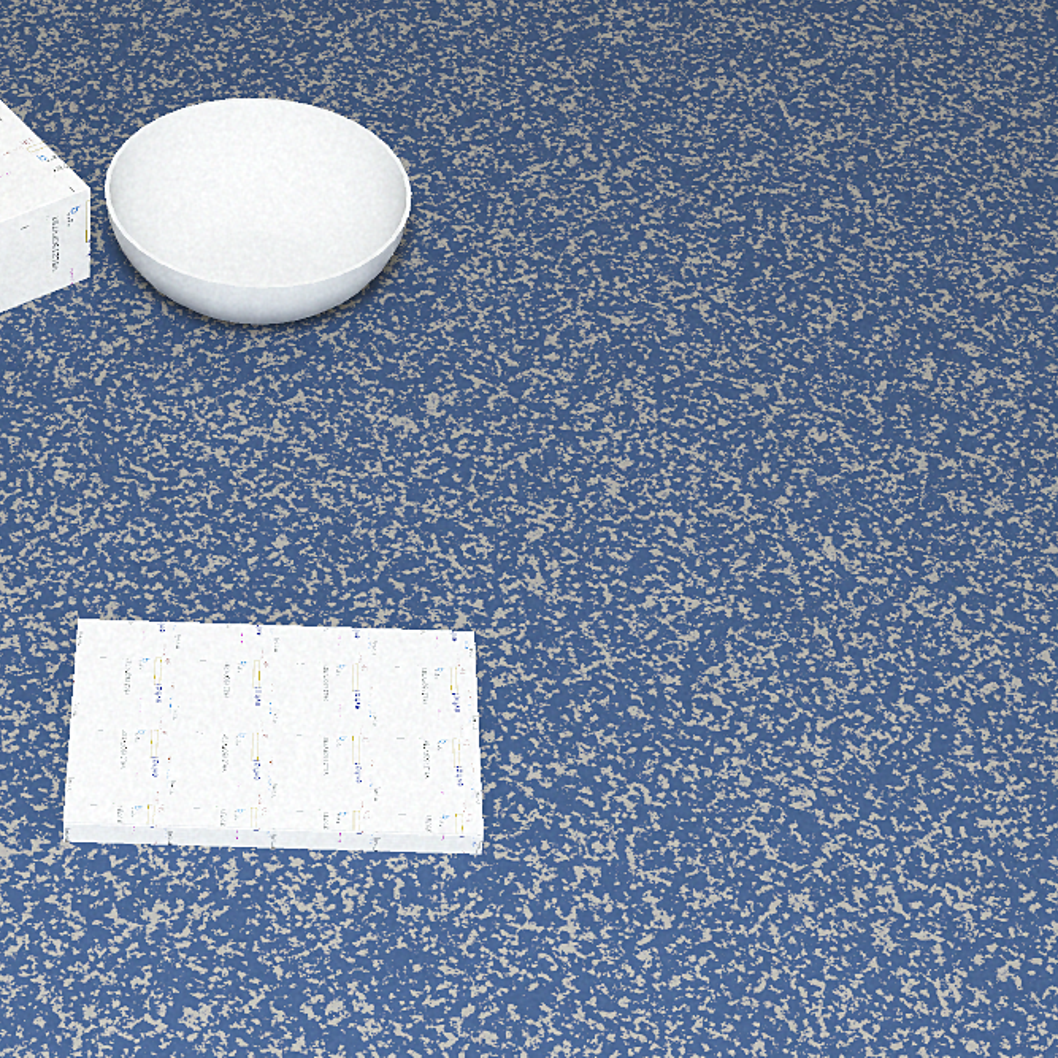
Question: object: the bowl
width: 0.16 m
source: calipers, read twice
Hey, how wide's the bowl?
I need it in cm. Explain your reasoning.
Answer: Actual size ≈ 16.0 cm, as given
There's nothing to calculate: the width is 16.0 cm.
